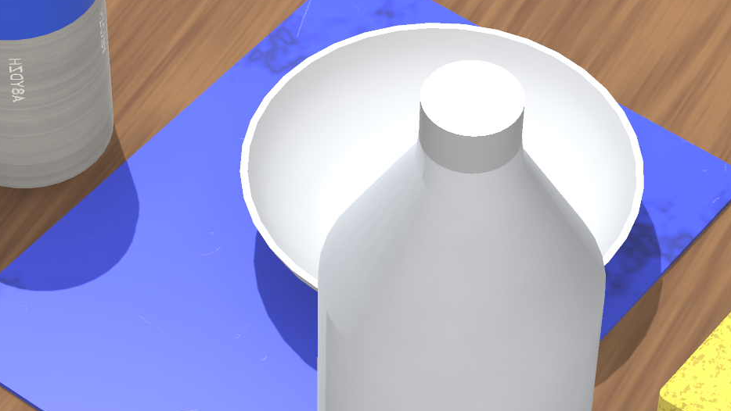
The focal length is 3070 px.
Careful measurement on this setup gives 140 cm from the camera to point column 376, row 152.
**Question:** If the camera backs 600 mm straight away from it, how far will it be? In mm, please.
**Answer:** That would be 2000 mm.

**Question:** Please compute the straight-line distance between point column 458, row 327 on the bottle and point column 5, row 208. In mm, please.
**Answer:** 441 mm

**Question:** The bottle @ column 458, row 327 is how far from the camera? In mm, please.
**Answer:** 991 mm from the camera.

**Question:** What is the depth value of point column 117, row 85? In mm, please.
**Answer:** The depth is 1436 mm.

